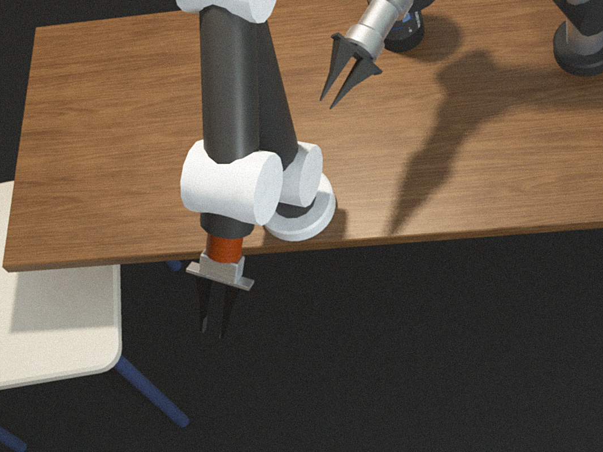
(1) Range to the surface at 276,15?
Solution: approximately 7.3 ft
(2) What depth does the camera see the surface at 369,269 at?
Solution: approximately 8.7 ft
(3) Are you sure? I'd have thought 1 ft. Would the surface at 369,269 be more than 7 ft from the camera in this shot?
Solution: yes
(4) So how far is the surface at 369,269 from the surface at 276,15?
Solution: approximately 2.2 ft
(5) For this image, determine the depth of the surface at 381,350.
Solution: approximately 8.4 ft
